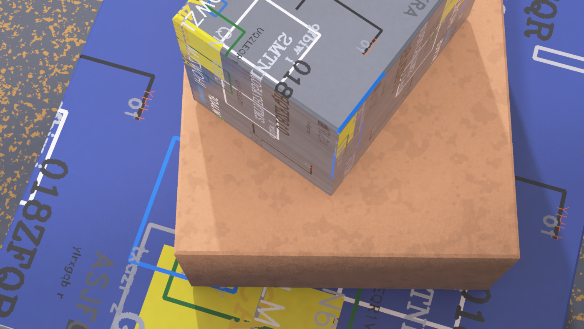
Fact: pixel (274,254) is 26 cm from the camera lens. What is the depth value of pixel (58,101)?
49 cm.
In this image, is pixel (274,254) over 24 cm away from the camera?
Yes.
